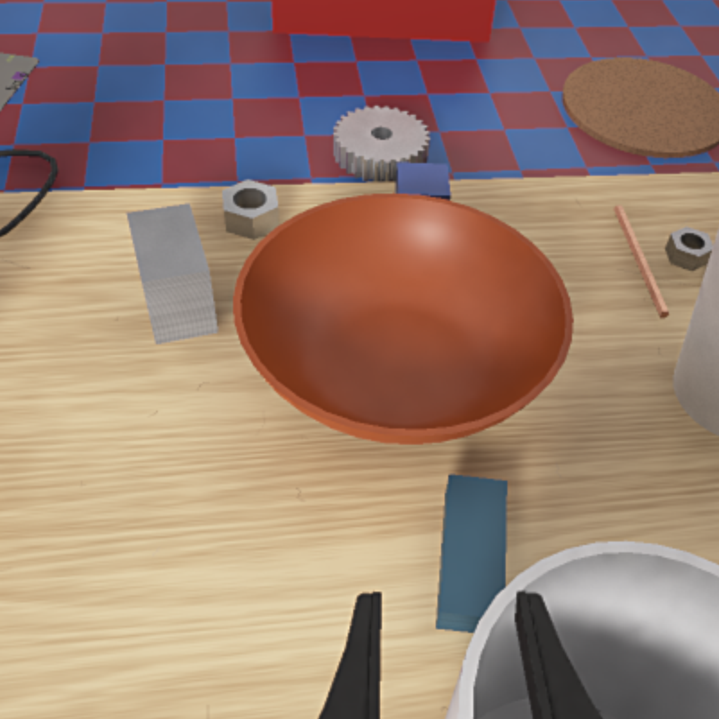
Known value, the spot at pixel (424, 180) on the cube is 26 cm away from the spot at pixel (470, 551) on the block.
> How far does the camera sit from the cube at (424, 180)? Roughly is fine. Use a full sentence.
The range from the camera to the cube at (424, 180) is 55 cm.
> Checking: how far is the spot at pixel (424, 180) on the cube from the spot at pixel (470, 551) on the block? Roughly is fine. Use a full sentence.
Going straight from the spot at pixel (424, 180) on the cube to the spot at pixel (470, 551) on the block covers 26 cm.
